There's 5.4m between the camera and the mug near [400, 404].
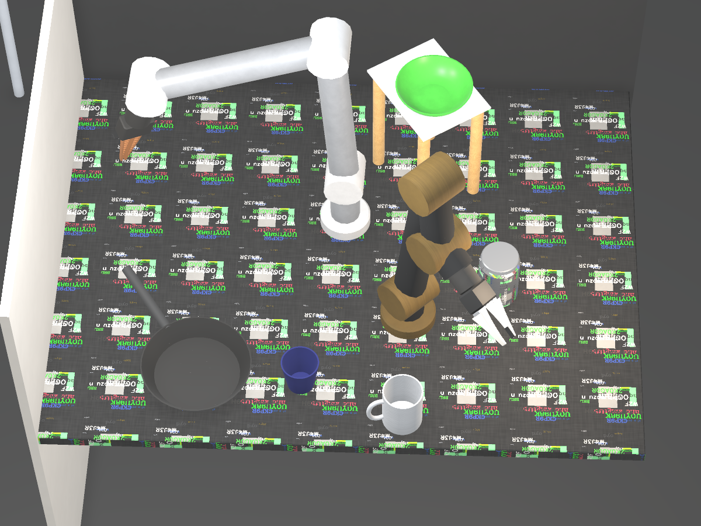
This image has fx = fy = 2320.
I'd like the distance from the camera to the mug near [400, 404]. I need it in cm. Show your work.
Depth = 540.0 cm (given)
So the depth is 540.0 cm.
